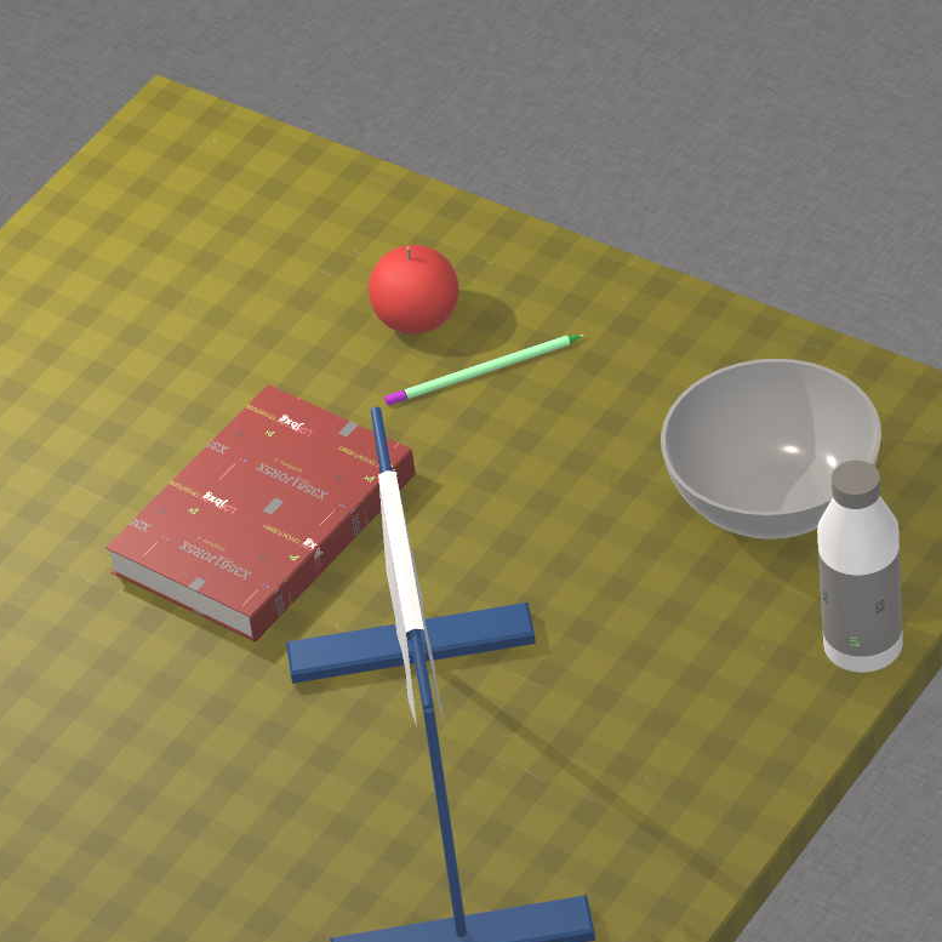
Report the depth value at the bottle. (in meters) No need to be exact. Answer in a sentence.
In camera coordinates, the bottle has a depth of 2.9 m.
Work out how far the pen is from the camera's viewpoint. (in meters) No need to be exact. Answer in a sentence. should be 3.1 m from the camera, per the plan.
The camera is separated from the pen by 3.2 m.
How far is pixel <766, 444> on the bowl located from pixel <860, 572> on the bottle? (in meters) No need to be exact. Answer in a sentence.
The distance from pixel <766, 444> on the bowl to pixel <860, 572> on the bottle is 0.2 m.
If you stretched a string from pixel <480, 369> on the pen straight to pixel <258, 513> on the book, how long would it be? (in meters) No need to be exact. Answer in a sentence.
From pixel <480, 369> on the pen to pixel <258, 513> on the book it is 0.2 m.
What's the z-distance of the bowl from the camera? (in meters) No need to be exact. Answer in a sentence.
The z-distance from the camera to the bowl is 3.1 m.
